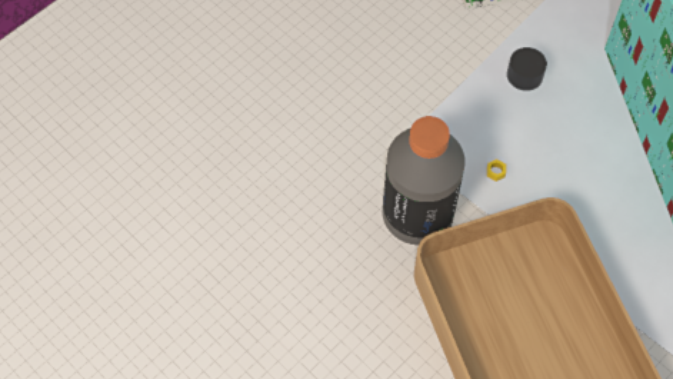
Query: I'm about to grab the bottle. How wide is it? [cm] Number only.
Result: 5.7
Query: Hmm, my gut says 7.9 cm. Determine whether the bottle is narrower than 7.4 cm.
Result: Yes.
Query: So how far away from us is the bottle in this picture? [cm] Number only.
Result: 87.5
